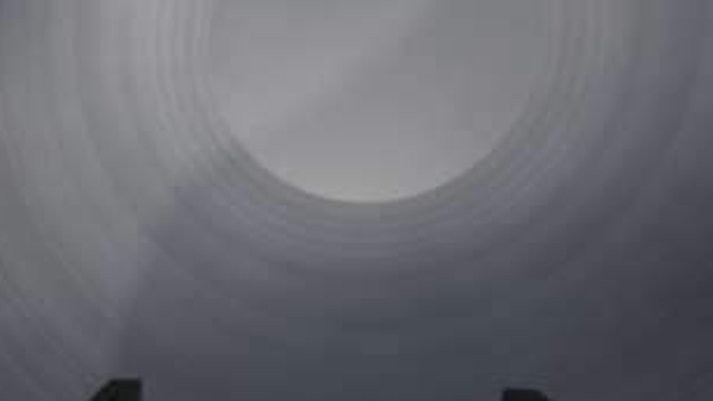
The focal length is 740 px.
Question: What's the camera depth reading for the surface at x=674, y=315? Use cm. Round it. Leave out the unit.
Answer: 15

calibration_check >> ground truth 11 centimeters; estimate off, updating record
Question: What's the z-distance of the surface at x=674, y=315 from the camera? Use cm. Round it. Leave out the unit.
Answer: 11

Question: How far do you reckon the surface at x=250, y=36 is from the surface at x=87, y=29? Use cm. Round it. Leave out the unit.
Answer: 2

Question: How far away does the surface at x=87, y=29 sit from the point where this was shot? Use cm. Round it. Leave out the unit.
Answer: 9

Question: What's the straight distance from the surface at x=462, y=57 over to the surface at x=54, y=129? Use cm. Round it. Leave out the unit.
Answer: 6

